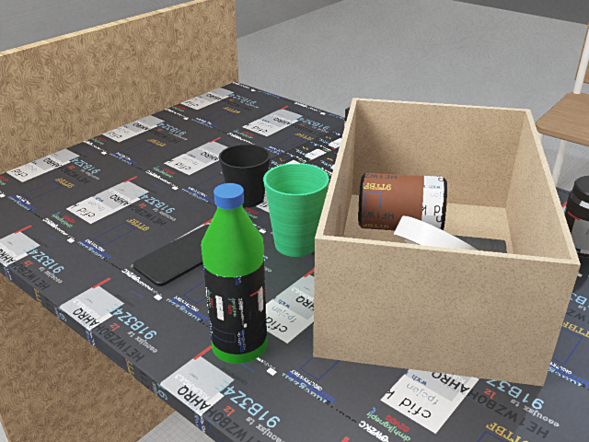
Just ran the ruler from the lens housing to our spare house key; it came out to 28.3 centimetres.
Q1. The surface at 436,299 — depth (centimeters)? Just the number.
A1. 66.5

